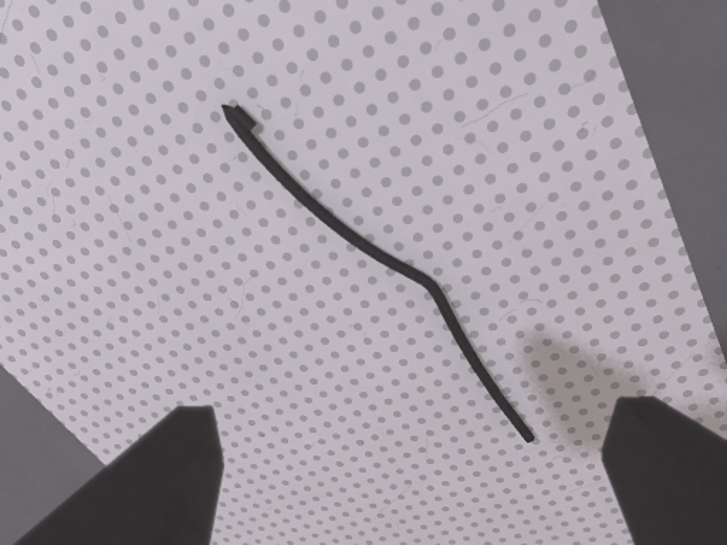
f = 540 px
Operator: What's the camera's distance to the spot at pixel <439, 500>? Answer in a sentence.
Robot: It's 27.6 centimetres away.
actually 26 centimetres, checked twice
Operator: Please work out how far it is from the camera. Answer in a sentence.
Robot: It's 26 centimetres away.
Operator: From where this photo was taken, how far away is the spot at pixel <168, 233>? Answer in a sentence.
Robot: The depth is 20.5 centimetres.
